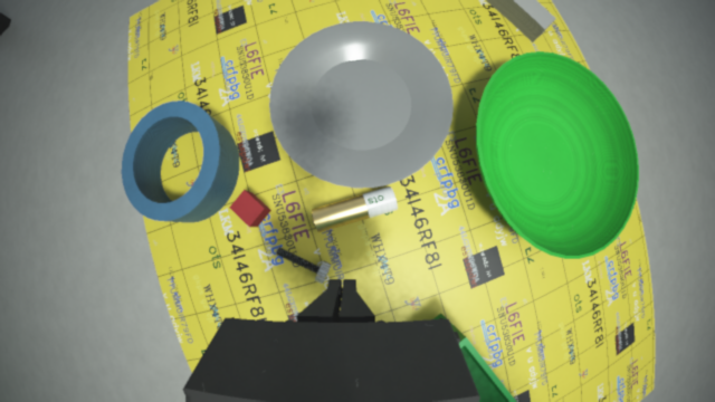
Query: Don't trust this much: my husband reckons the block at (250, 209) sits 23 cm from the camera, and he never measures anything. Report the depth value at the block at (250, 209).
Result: 25.7 cm.
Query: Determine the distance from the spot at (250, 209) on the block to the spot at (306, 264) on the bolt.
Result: 6.6 cm.
